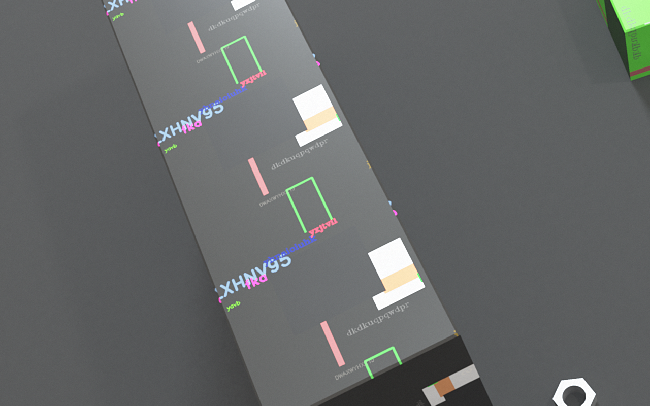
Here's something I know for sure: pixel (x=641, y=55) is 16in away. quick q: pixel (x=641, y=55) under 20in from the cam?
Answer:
Yes.
